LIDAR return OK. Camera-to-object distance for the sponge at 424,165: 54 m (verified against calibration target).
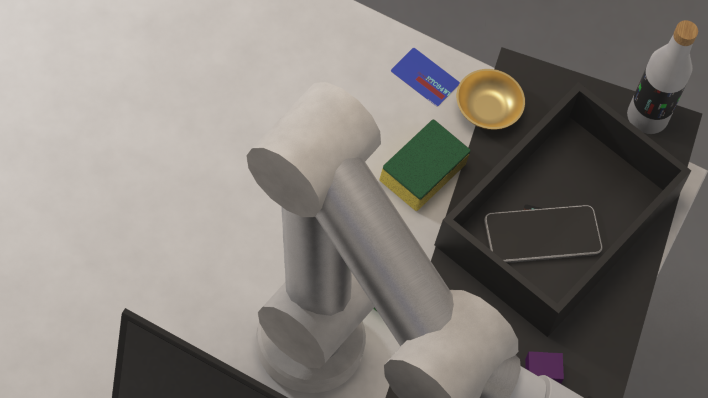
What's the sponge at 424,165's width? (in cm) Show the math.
54 m can't be right, so I'll go by the picture.
Depth ≈ 357.0 cm
Endpoints: (405, 144), (444, 185)
Size in pixels = √((444 − 405)² + (185 − 144)²) = 57 px
Focal length ≈ 2610 px
True size = depth × size in pixels / focal length = 357.0 × 57 / 2610 = 7.8 cm
